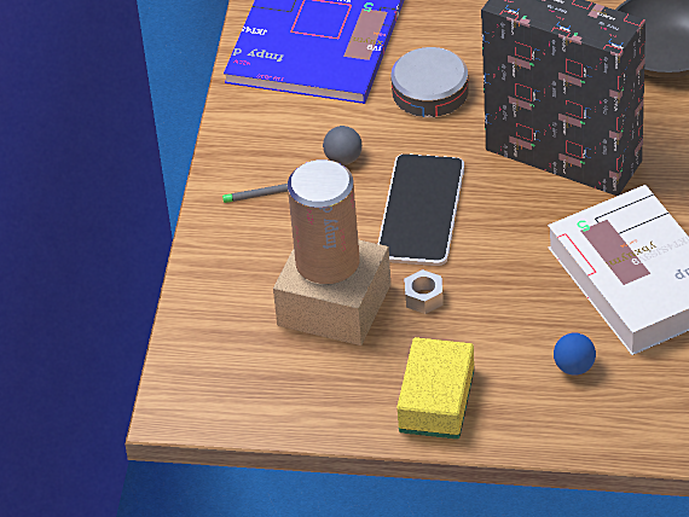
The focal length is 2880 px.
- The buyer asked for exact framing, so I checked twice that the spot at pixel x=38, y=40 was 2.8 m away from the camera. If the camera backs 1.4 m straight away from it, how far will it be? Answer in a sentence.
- That comes to 4.2 m.
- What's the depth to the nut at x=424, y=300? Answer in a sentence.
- That's 2.5 m.
